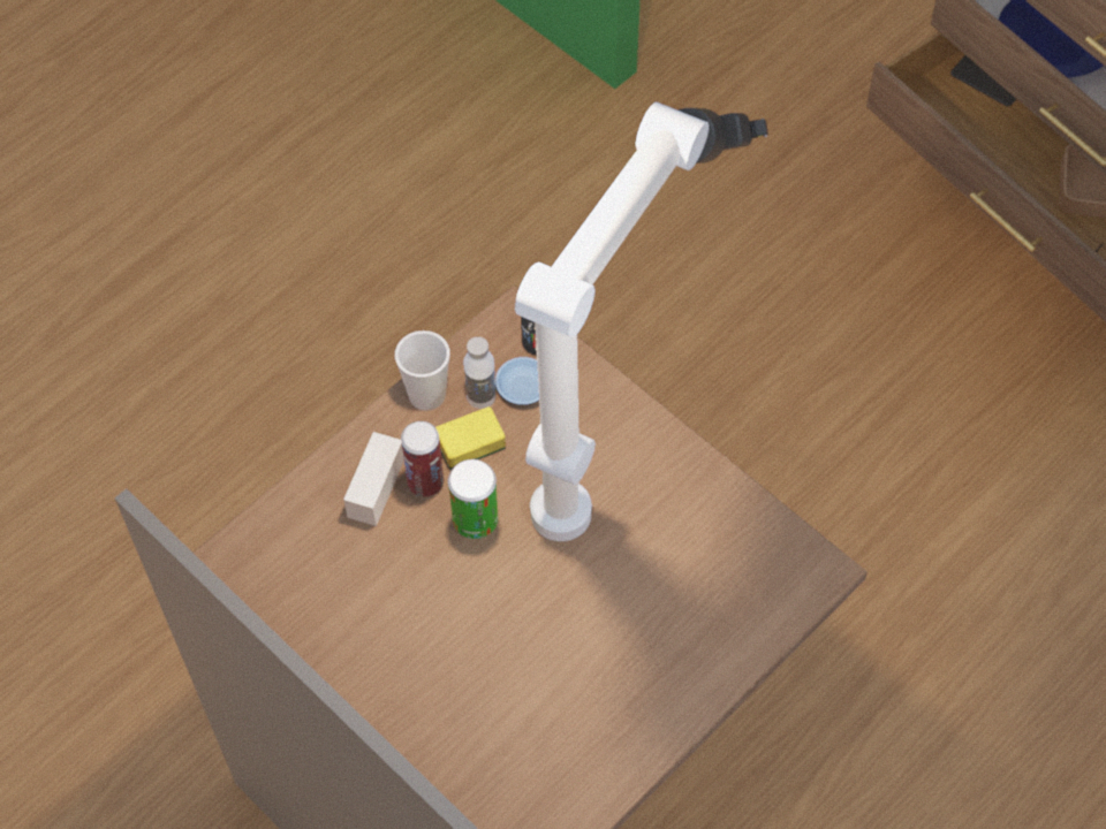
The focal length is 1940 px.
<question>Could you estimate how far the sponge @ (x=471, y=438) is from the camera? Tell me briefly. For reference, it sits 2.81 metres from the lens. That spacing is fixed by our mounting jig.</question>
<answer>Depth: 2.81 metres.</answer>
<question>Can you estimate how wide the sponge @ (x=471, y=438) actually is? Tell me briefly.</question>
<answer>0.09 metres wide.</answer>
